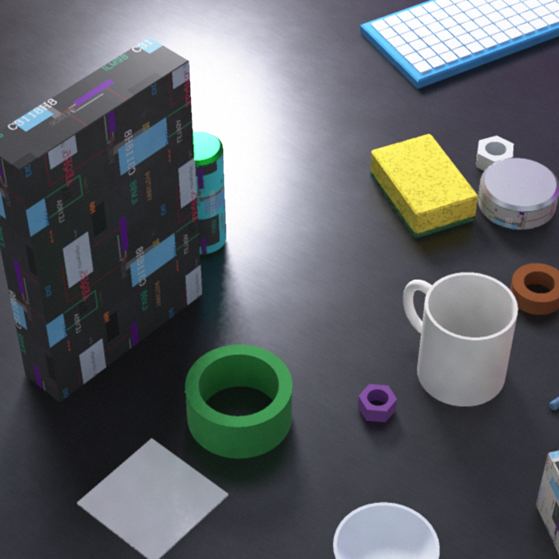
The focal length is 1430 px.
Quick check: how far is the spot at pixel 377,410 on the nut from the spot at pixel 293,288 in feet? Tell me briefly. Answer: They're about 0.6 feet apart.
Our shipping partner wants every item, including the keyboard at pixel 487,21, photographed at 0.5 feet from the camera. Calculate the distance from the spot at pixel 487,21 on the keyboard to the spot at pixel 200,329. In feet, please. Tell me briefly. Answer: 2 feet
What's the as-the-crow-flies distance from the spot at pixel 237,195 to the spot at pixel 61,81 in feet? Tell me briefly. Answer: Looks like 1 foot.
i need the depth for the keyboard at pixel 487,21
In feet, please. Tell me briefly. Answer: The camera is 5.9 feet from the keyboard at pixel 487,21.
